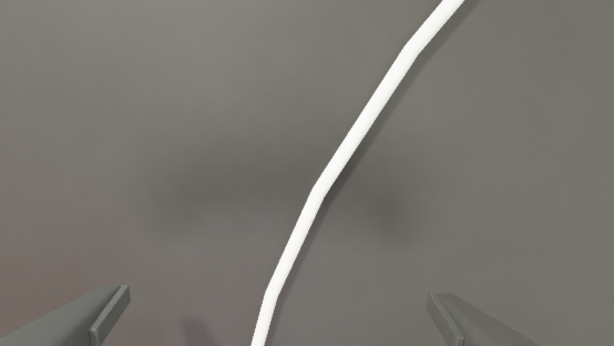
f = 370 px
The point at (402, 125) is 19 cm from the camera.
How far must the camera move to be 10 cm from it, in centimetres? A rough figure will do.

9 cm.

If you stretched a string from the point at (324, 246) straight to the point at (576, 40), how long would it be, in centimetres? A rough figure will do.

Approx. 16 cm.

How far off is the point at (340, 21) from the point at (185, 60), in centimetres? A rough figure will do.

Approx. 8 cm.

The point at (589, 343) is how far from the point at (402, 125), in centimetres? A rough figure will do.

Approx. 18 cm.

